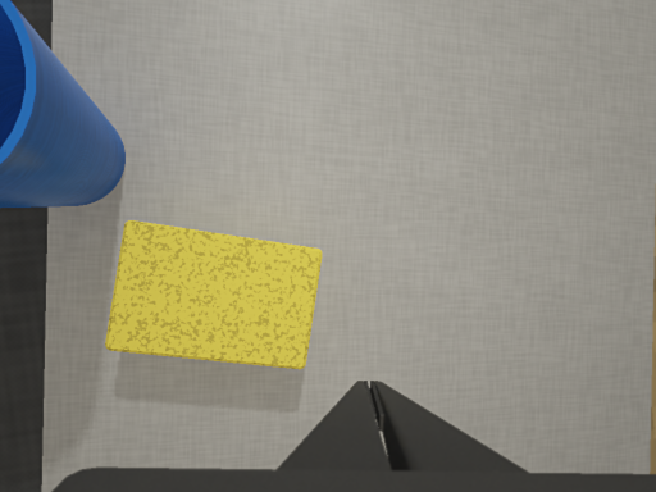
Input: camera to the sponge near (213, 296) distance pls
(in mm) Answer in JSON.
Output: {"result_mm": 205}
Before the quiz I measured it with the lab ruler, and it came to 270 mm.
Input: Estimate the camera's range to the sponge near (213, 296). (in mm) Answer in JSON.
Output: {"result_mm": 270}
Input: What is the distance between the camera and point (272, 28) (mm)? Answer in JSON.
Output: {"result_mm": 317}
